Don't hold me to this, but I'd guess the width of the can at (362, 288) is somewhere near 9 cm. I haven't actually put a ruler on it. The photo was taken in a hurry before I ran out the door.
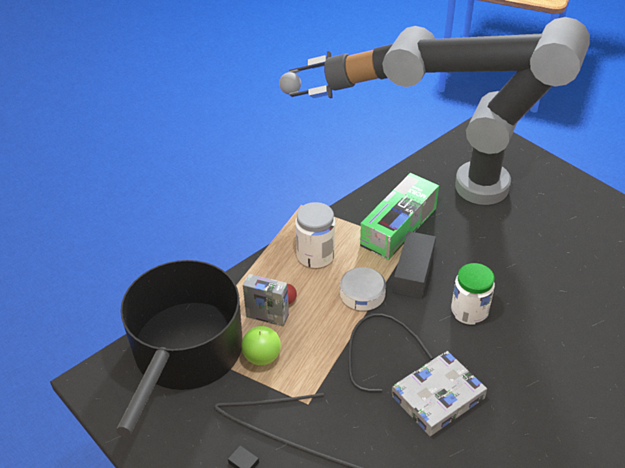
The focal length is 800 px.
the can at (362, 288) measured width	8 cm
